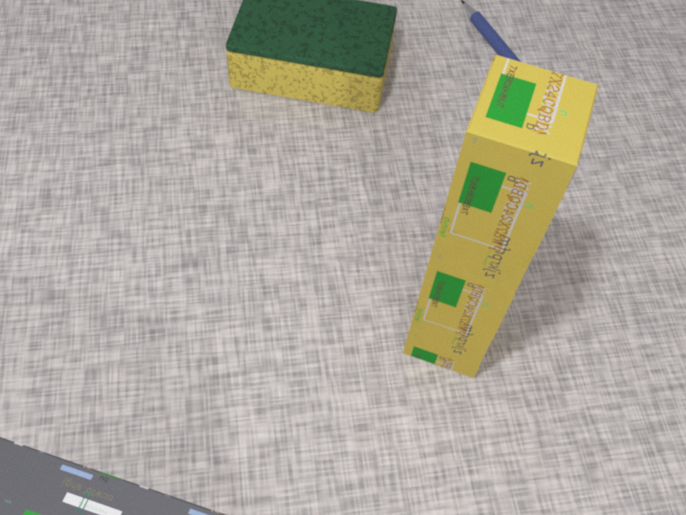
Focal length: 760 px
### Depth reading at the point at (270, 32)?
about 0.539 m

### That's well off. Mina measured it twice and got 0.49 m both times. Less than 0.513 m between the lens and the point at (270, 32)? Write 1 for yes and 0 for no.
1

